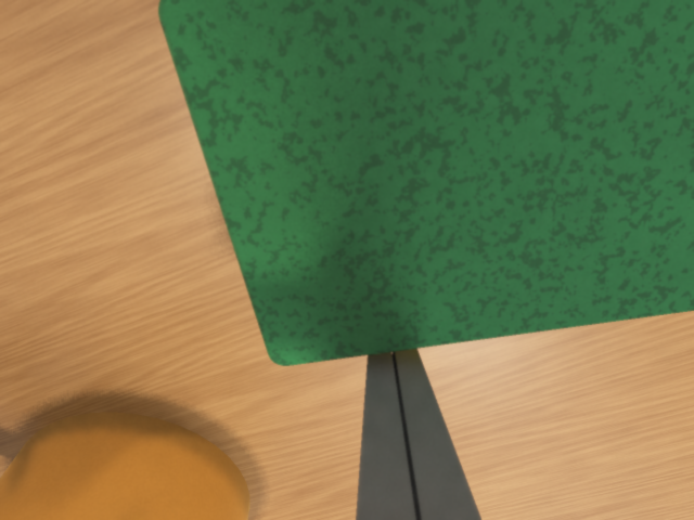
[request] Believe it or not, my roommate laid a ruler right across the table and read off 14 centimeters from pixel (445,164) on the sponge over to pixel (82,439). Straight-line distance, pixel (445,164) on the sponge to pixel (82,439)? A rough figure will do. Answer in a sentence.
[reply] In the real scene, pixel (445,164) on the sponge and pixel (82,439) are separated by 14 centimeters, point to point.
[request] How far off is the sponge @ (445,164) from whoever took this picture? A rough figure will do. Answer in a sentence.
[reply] The depth at the sponge @ (445,164) is 8 centimeters.
